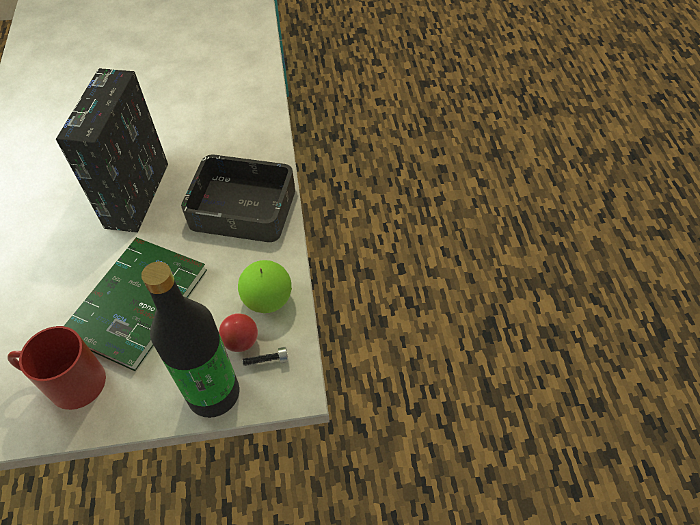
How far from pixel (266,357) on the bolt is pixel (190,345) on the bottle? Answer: 20.5 centimeters
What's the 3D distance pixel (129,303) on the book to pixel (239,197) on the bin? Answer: 26.9 centimeters
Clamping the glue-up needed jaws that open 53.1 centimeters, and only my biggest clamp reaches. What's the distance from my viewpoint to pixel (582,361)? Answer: 195.4 centimeters
